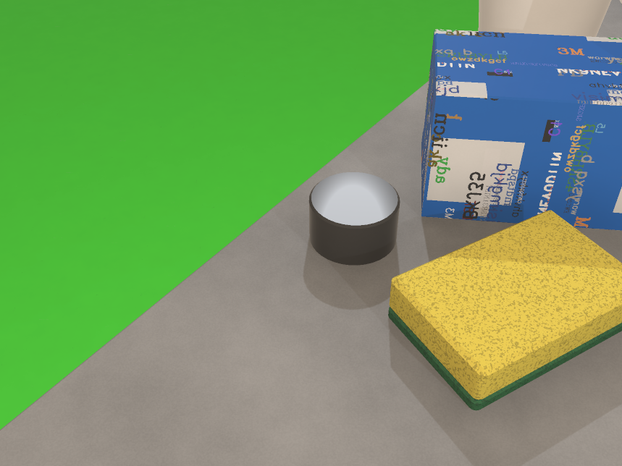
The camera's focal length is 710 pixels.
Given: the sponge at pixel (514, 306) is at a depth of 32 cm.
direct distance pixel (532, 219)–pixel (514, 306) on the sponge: 6.6 cm
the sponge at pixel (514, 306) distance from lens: 32 cm
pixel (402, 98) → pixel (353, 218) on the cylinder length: 228.7 cm
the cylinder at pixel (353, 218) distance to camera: 36.7 cm
